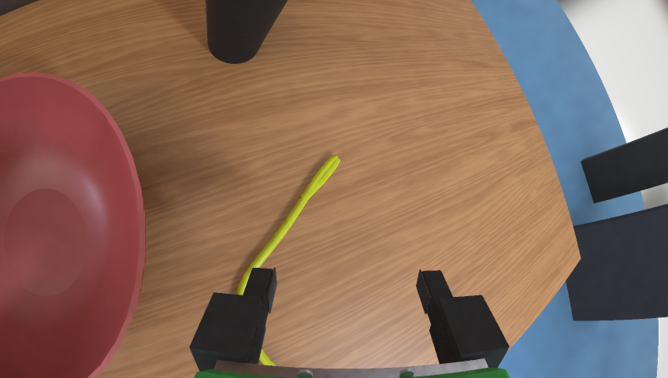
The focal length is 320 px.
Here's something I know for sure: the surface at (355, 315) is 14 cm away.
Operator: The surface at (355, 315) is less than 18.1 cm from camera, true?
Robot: Yes.
